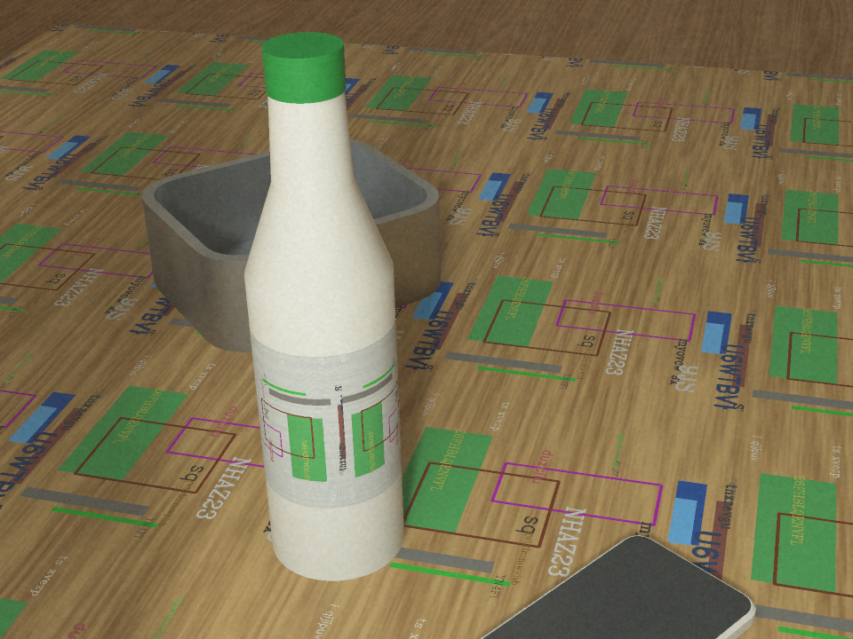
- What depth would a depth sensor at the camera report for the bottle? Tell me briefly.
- Depth: 0.507 m.
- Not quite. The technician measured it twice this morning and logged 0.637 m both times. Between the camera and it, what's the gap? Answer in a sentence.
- The answer is 0.637 m.
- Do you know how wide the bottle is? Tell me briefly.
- 0.074 m wide.
